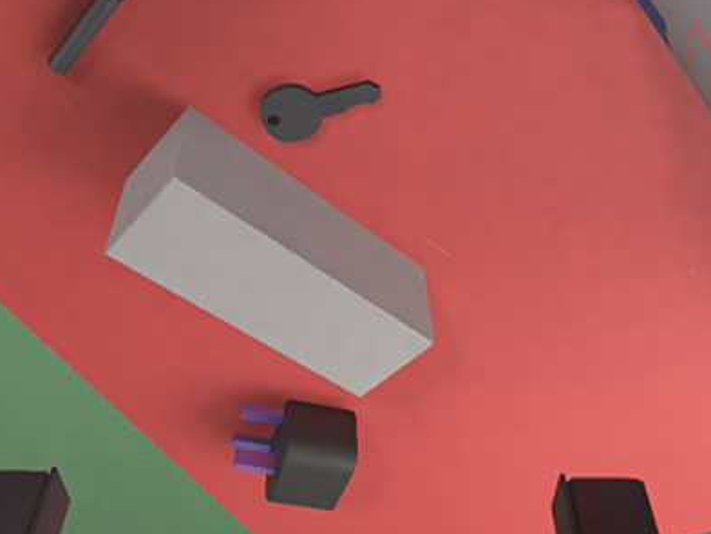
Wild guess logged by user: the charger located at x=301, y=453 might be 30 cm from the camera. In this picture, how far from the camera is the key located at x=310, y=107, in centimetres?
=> 25 cm
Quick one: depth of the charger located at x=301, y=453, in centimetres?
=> 33 cm
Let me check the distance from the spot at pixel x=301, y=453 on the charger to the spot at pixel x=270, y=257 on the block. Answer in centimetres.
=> 11 cm
